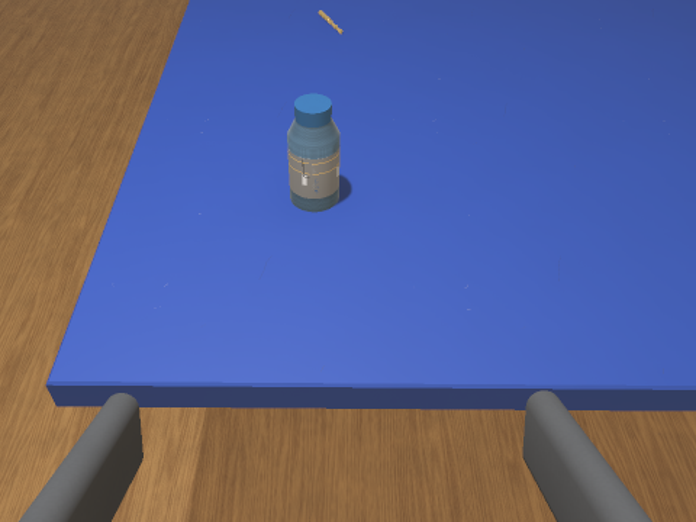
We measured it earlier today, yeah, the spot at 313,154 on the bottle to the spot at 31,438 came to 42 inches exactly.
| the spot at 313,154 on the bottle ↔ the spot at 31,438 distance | 42 inches |
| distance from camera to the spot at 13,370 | 58.2 inches |
